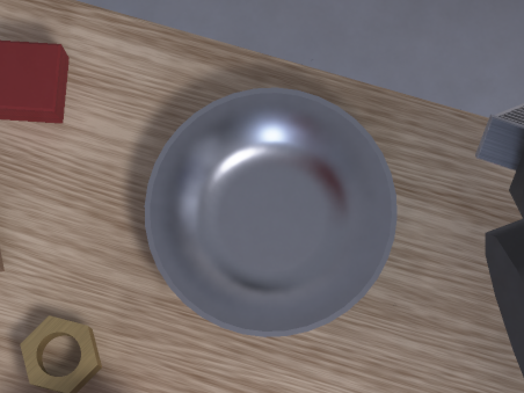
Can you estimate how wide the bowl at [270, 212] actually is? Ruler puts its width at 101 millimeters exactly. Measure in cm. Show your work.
Physical size = 10.1 cm (your figure)
Answer: 10.1 cm
